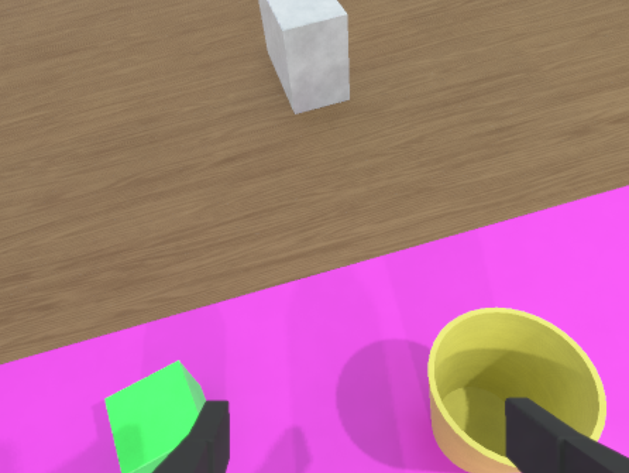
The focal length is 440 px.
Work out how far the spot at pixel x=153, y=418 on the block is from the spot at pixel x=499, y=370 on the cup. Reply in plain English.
Around 22 cm.

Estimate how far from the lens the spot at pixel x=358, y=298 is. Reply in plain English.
Around 37 cm.

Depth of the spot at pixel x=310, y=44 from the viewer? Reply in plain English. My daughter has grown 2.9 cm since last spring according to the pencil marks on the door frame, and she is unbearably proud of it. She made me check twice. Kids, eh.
The depth is 174 cm.

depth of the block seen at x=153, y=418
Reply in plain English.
Approximately 27 cm.

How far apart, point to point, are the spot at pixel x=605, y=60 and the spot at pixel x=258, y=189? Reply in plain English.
My estimate is 162 cm.

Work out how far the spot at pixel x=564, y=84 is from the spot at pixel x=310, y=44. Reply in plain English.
About 109 cm, straight-line.

